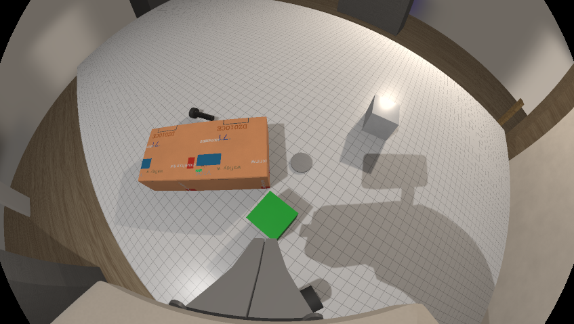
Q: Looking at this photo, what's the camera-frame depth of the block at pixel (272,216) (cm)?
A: 15.8 centimeters
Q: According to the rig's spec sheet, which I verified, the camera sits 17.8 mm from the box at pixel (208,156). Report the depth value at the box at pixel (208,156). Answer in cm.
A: 17.8 mm can't be right. It looks like about 17.8 centimeters.
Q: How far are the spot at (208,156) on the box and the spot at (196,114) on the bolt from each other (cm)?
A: 9.4 centimeters
